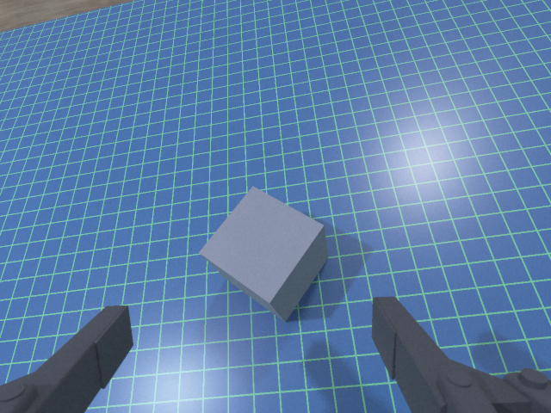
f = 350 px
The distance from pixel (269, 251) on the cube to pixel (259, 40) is 0.242 m.
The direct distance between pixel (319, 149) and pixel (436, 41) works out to 0.143 m.
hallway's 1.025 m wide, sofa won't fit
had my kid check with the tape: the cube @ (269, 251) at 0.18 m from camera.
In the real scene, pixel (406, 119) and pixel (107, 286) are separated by 0.25 m, point to point.
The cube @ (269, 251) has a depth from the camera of 0.18 m.
